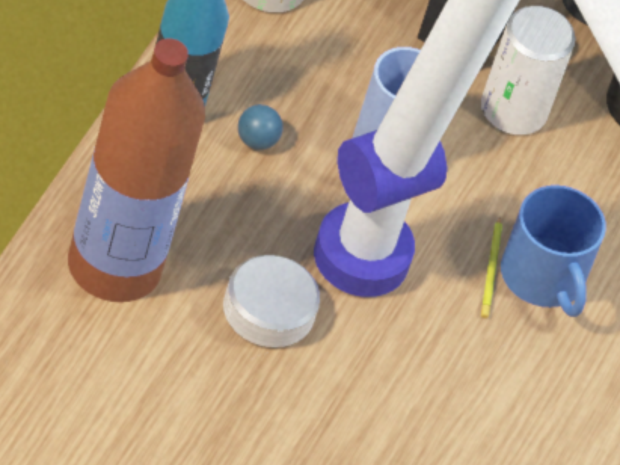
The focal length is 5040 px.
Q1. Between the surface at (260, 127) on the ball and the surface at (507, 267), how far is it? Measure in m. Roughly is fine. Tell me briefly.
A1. It comes to 0.3 m.

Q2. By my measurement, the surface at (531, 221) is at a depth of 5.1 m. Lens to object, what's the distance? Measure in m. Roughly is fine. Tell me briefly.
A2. The camera is 5.1 m from the surface at (531, 221).

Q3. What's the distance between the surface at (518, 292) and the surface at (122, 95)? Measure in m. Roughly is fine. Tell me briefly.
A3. I get 0.5 m.

